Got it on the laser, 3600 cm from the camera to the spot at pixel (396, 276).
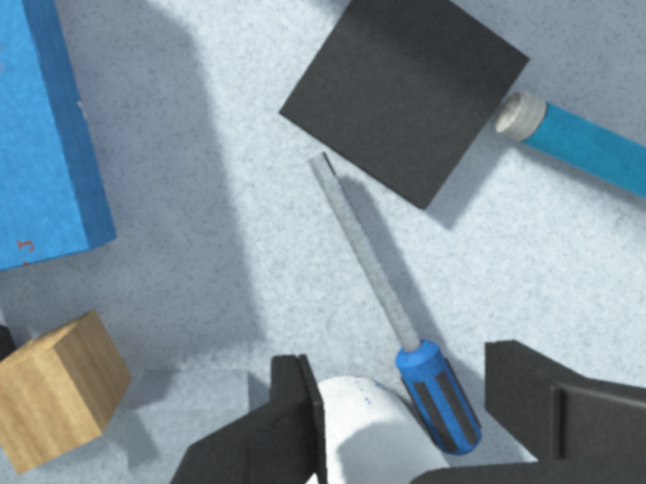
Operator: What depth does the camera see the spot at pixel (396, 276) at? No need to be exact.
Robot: That 3600 cm doesn't fit this picture. I'd estimate 22 cm.
